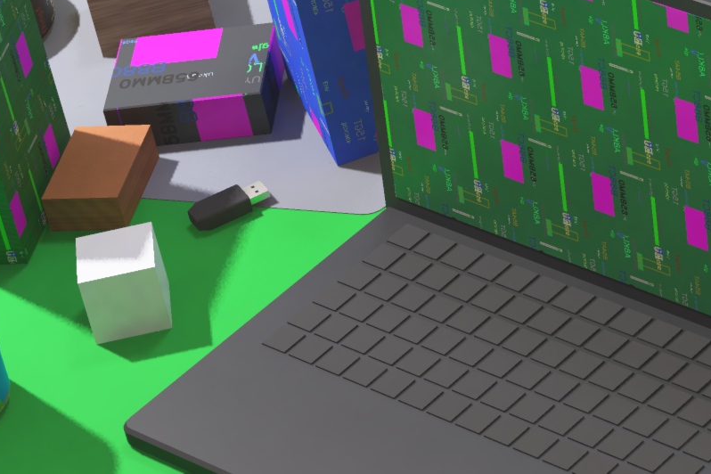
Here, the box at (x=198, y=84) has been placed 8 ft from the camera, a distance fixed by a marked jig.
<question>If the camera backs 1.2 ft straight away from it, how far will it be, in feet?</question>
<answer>9.2 ft</answer>
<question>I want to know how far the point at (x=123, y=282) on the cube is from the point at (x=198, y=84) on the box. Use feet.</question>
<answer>about 0.6 ft</answer>
